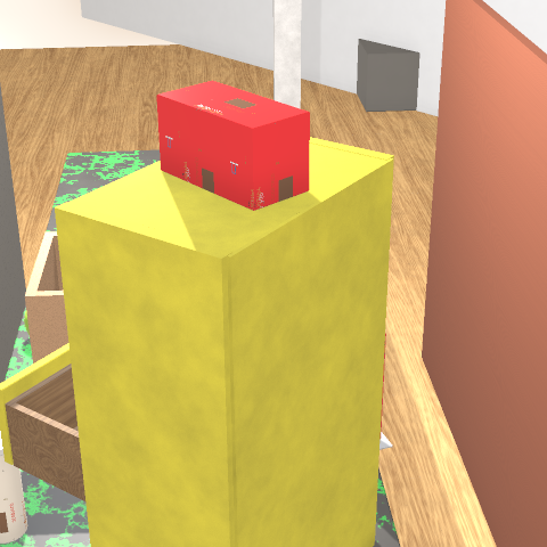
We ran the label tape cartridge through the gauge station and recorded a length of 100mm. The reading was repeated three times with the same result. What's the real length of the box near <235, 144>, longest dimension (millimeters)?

150mm.

